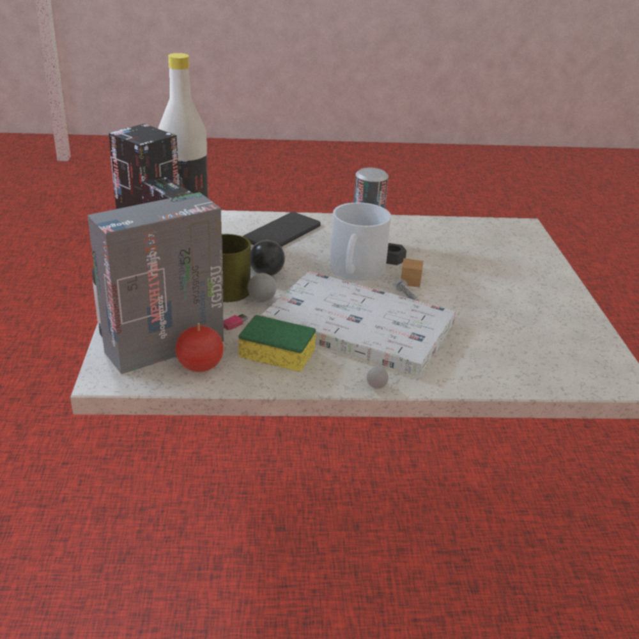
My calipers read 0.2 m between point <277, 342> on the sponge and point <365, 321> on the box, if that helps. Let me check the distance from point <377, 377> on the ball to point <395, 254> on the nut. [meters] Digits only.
0.475
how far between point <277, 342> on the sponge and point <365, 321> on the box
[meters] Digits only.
0.2
